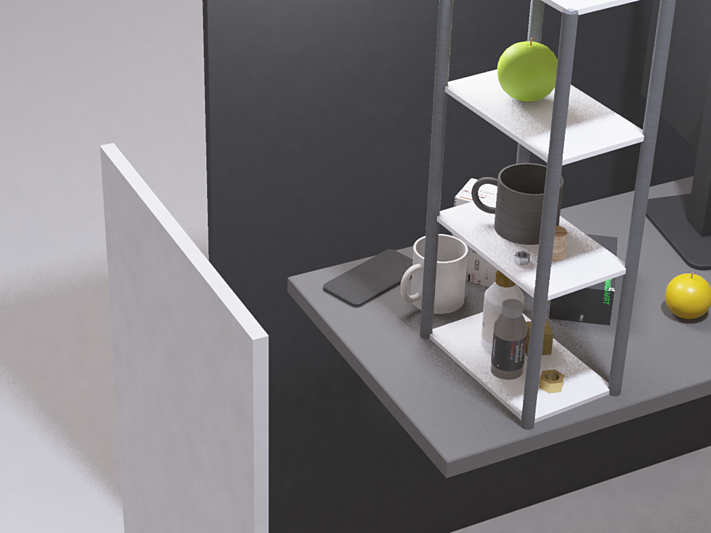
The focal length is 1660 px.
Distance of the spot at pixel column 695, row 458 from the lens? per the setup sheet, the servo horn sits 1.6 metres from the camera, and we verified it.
3.75 metres.
